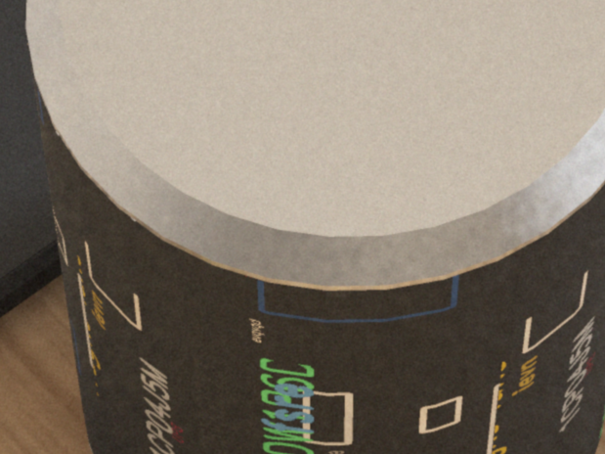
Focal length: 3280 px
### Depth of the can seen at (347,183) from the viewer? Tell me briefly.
The z-distance from the camera to the can seen at (347,183) is 35.9 centimeters.

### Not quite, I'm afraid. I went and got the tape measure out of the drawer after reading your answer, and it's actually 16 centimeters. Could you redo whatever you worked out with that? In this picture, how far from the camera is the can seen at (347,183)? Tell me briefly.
The can seen at (347,183) sits 16 centimeters from the camera.

